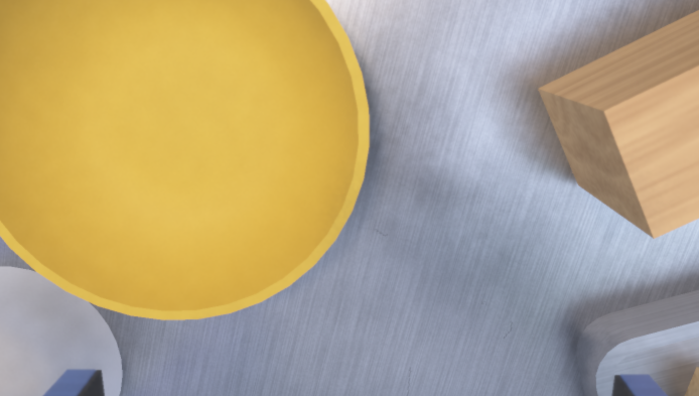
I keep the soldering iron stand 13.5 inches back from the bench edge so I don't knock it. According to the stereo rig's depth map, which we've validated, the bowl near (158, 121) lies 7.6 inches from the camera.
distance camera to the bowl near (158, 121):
7.6 inches.
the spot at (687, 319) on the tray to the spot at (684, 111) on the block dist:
3.6 inches.
